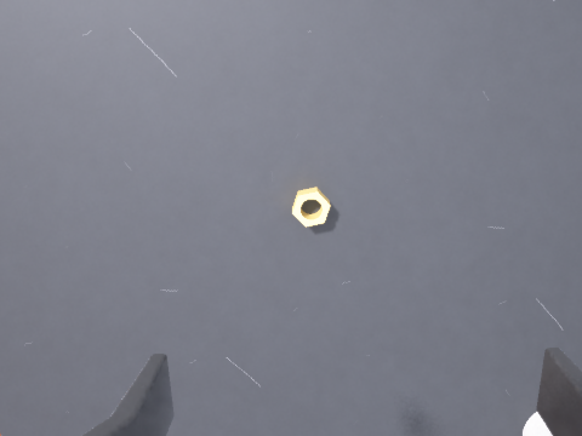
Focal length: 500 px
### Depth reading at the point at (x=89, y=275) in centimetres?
31 centimeters.

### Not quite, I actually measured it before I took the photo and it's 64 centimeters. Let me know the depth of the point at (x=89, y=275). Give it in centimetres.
64 centimeters.

